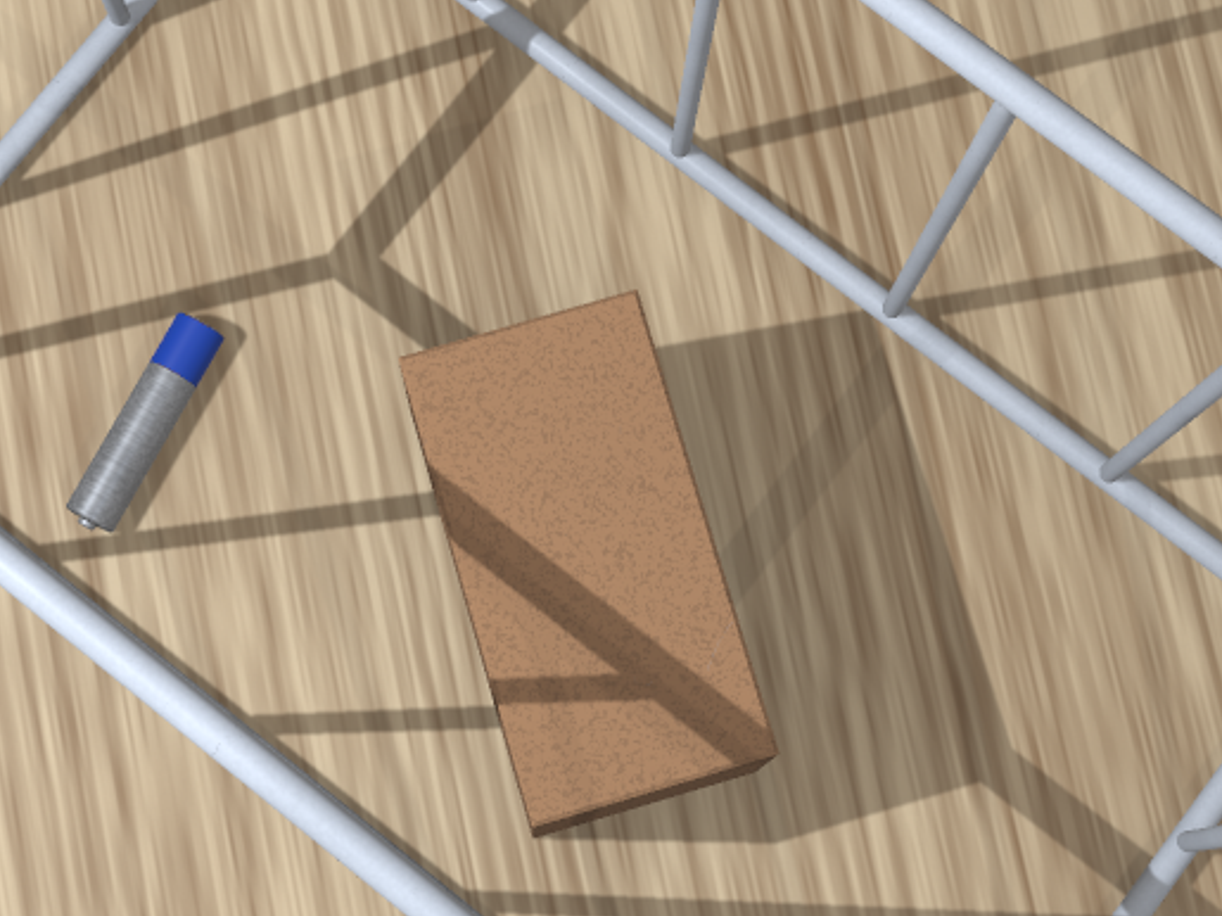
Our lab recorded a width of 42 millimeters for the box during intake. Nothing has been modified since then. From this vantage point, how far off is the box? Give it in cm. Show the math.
Real size = 4.2 cm, as given
Endpoints: (465, 598), (707, 528)
Size in pixels = sqrt((707 - 465)**2 + (598 - 528)**2) = 252 px
Focal length ~ 3160 px
Depth = focal length * real size / size in pixels = 3160 * 4.2 / 252 = 52.7 cm
